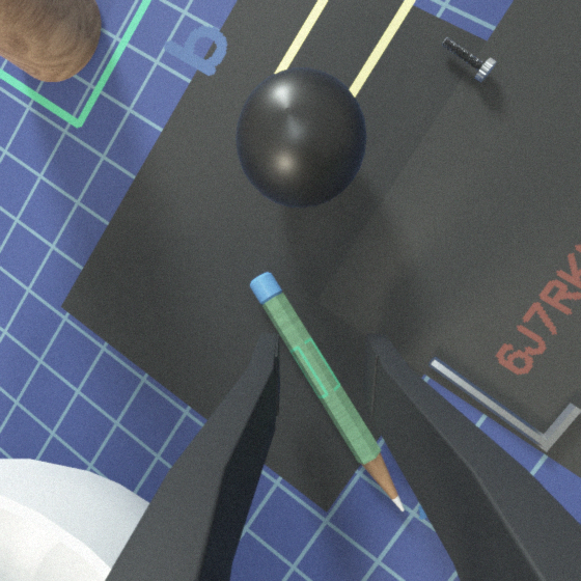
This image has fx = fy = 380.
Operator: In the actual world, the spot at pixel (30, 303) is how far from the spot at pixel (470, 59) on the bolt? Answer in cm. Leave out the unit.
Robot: 20.4
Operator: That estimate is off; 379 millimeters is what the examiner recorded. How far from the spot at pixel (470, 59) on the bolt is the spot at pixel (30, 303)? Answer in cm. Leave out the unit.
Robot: 37.9
